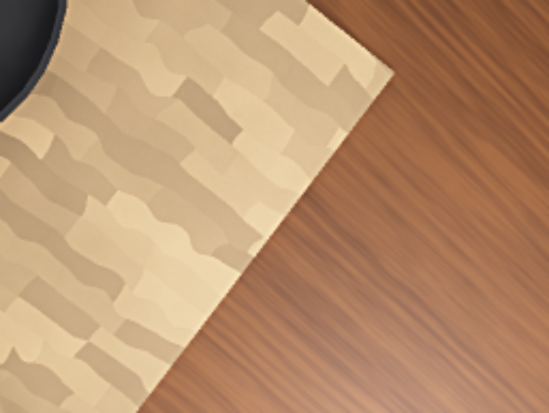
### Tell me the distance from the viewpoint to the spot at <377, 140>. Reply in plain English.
Estimated at 30.1 centimeters.

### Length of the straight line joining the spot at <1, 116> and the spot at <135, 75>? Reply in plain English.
Approximately 5.8 centimeters.

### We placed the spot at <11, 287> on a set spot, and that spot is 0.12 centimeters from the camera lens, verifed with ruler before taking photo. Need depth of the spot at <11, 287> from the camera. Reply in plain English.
I think there's been a mix-up: it looks like 30.5 centimeters, not 0.12 centimeters.

